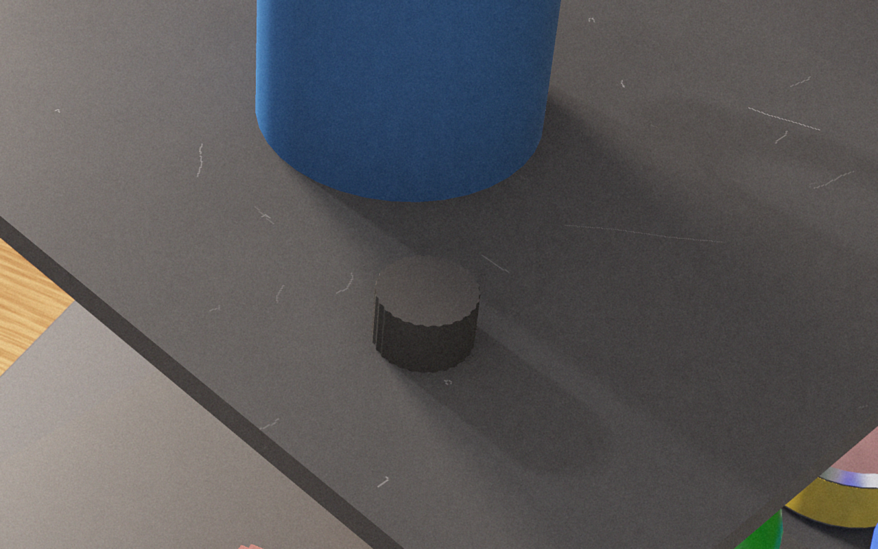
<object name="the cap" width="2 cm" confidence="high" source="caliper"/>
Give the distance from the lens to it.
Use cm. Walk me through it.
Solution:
Physical size ≈ 2.0 cm (as stated)
Edge pixels: (373, 307), (477, 320)
Size in the image = √((477 − 373)² + (320 − 307)²) = 105 px
Focal length ≈ 1880 px
Distance = focal length × physical size ÷ size in the image = 1880 × 2.0 ÷ 105 = 35.8 cm
